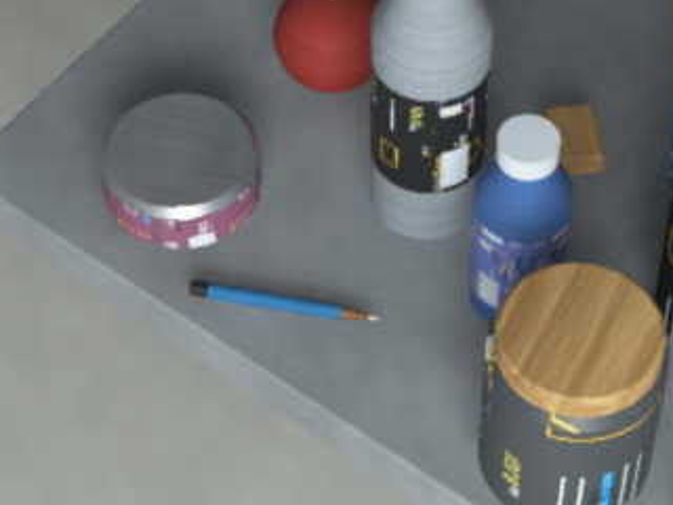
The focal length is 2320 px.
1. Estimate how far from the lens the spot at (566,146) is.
49.3 inches
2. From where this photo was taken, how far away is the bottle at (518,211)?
44.2 inches
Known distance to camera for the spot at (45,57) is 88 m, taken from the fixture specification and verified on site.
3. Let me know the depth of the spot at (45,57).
It looks closer to 87.7 inches, so I'd double-check that 88 m.
